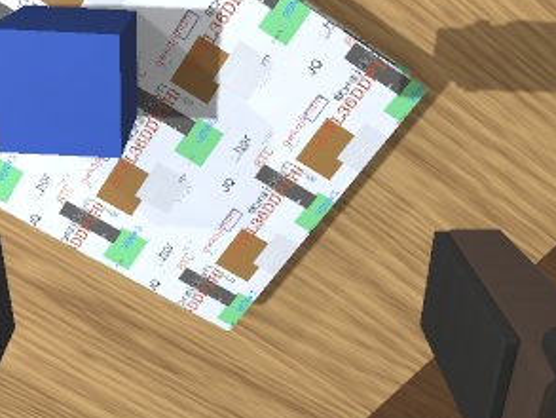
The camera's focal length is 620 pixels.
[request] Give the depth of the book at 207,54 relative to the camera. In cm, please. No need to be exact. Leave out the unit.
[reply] 24
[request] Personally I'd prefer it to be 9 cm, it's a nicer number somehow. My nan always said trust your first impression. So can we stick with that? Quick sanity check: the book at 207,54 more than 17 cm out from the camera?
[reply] Yes.
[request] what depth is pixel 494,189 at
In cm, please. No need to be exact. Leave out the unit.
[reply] 31
